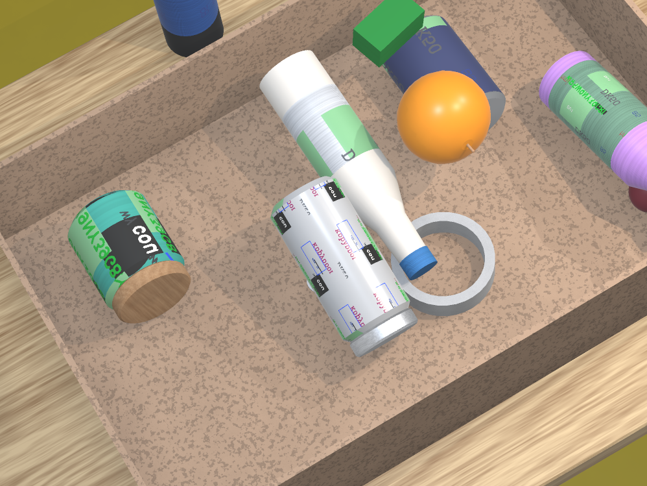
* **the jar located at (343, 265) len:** 16 cm.
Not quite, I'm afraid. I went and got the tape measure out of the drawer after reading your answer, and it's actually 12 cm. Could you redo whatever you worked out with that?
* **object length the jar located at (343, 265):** 12 cm.
